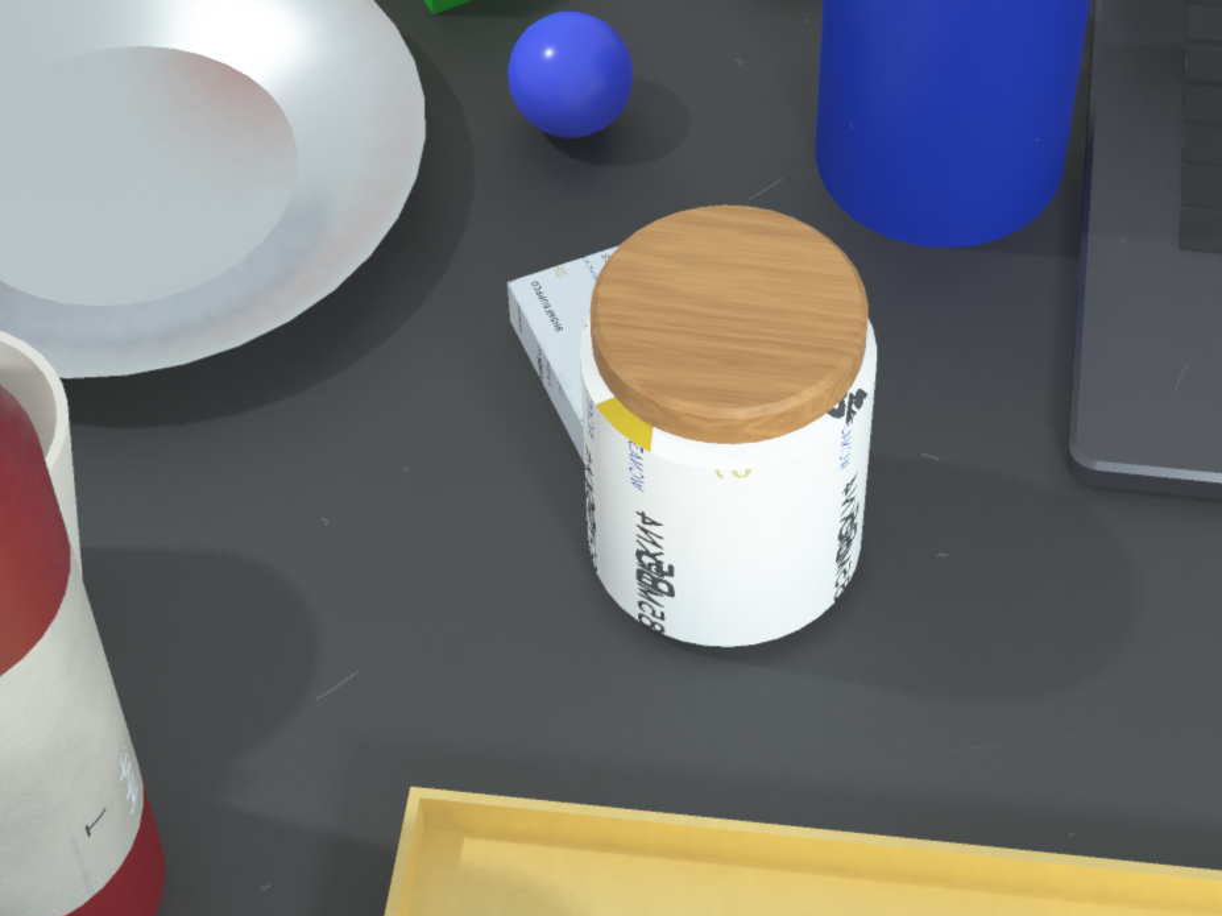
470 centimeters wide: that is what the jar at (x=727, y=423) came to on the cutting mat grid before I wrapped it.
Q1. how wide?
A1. About 7.9 centimeters, going by the photo. Is 470 centimeters a typo?

